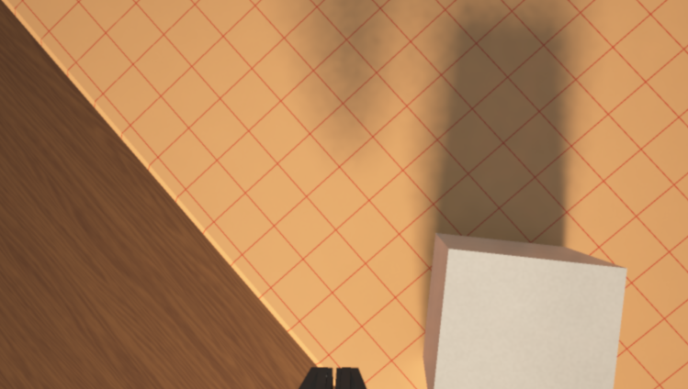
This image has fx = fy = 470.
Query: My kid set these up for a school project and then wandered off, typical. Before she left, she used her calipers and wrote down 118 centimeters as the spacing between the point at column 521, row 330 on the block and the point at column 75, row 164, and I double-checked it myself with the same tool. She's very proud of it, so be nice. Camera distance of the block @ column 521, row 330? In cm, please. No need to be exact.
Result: around 9 centimeters
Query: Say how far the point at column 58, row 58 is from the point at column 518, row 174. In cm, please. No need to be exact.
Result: around 14 centimeters
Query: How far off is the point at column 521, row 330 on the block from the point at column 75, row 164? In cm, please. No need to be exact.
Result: 118 centimeters
